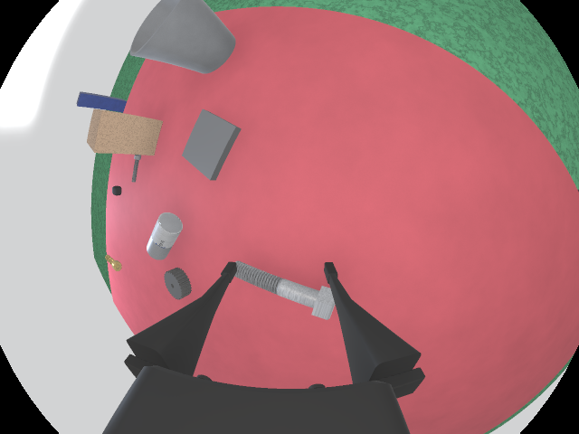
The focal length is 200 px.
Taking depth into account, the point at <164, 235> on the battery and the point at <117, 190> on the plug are 23 centimeters apart.
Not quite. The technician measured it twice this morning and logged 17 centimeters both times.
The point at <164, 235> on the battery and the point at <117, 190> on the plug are 17 centimeters apart.
